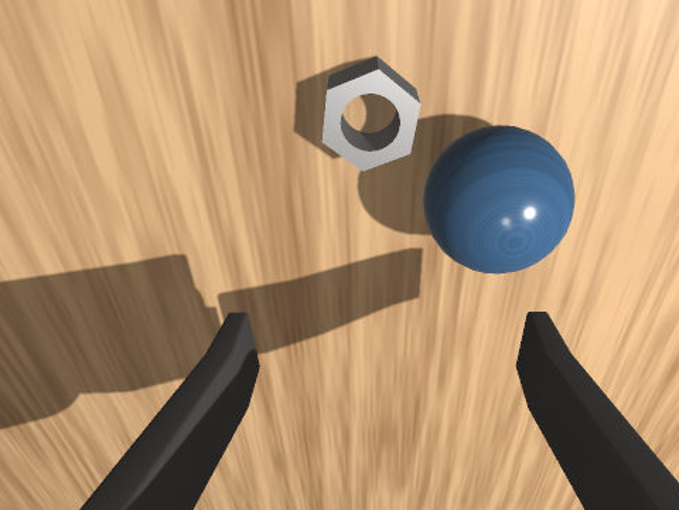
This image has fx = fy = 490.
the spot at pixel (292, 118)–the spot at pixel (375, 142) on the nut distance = 27 mm
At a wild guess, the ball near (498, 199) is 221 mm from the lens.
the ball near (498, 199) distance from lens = 119 mm
